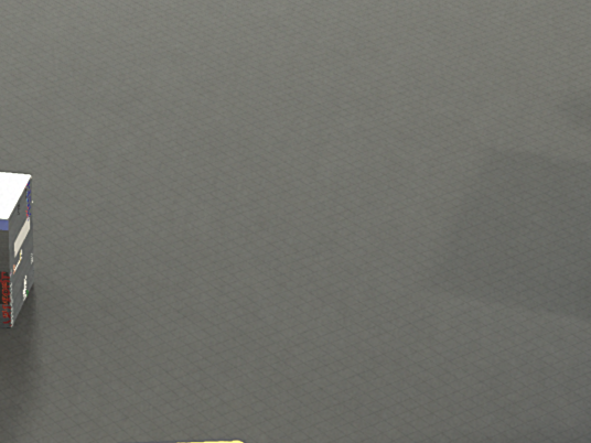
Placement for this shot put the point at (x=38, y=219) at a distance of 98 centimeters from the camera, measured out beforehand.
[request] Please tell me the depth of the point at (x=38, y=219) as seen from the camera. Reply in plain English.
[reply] The point at (x=38, y=219) has a depth from the camera of 98 centimeters.
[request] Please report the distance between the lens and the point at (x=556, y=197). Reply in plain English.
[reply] The point at (x=556, y=197) sits 102.3 centimeters from the camera.
